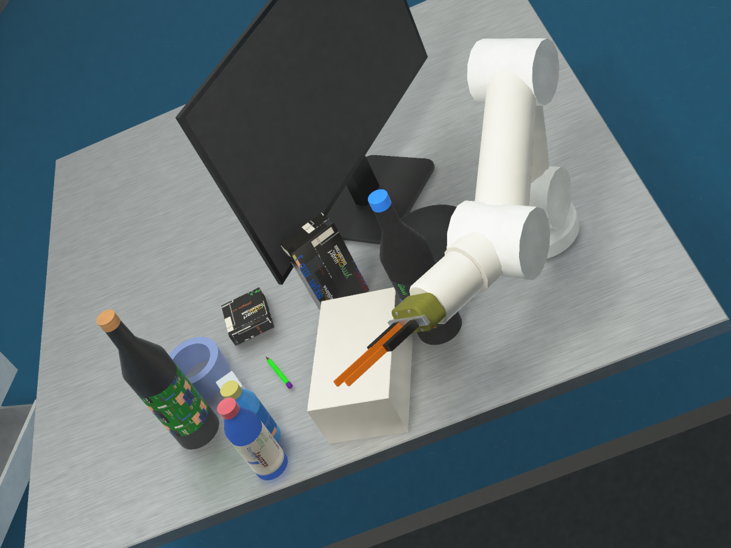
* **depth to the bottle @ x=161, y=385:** 1.57 m
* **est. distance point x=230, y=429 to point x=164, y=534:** 0.23 m
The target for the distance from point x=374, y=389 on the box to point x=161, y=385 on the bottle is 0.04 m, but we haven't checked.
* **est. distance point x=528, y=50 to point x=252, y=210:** 0.5 m
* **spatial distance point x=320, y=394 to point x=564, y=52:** 2.08 m
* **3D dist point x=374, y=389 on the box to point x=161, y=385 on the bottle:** 0.33 m
